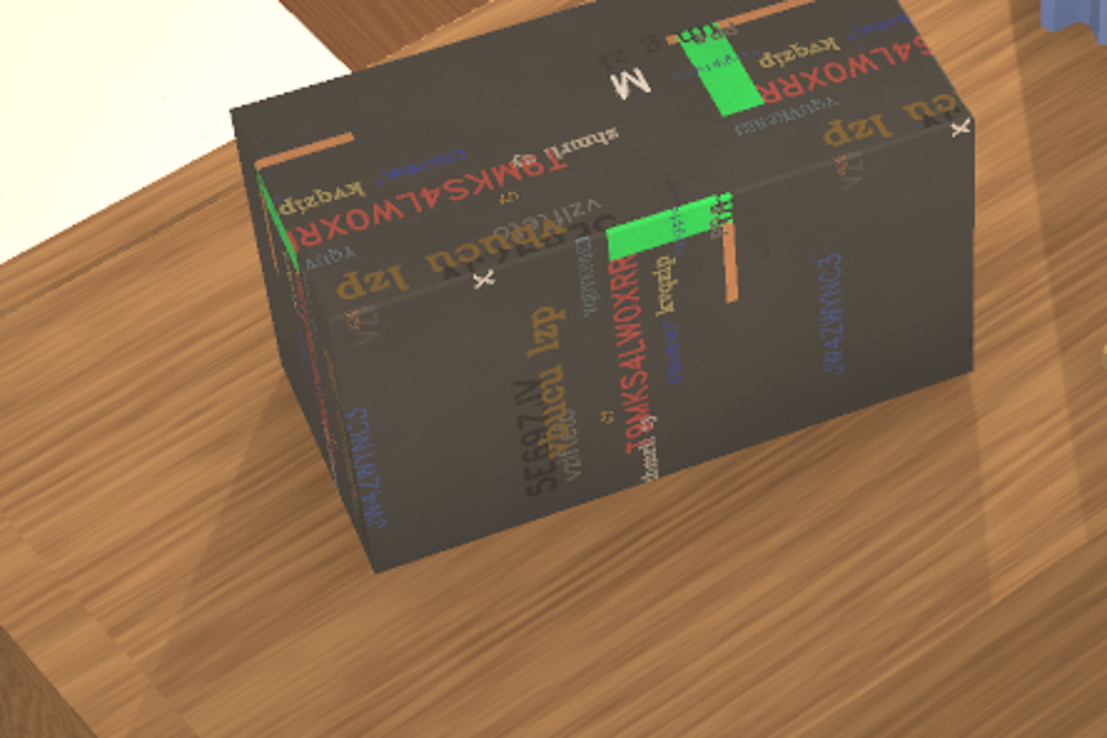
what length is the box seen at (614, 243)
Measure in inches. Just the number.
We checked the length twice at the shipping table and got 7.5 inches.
7.5
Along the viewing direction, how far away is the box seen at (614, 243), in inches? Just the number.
35.8
